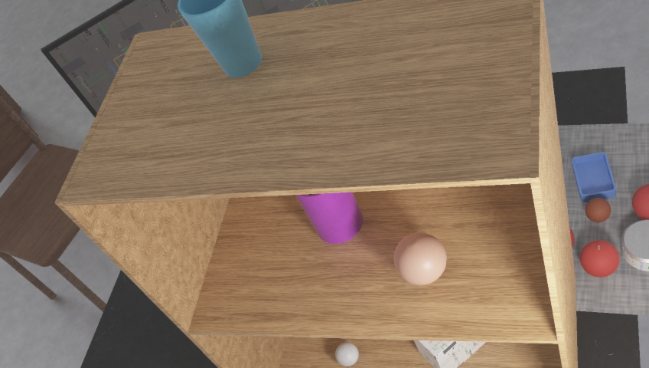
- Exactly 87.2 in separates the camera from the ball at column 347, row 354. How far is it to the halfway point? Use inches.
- That would be 43.6 in.
